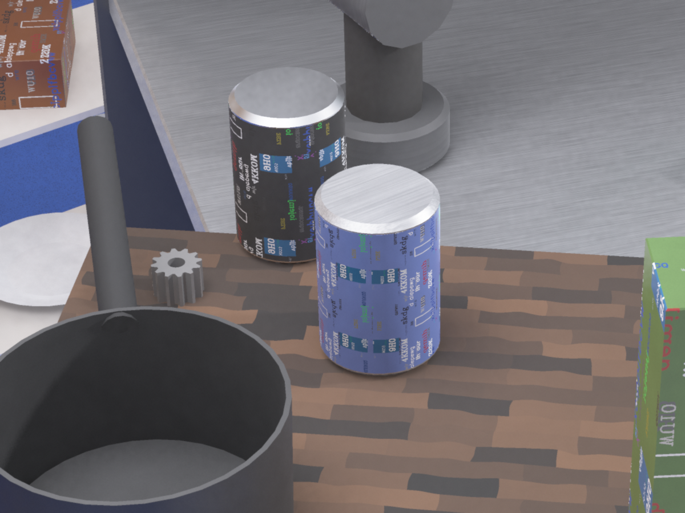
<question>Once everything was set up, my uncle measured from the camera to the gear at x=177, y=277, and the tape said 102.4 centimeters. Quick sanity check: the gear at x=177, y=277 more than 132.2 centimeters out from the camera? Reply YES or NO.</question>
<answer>NO</answer>
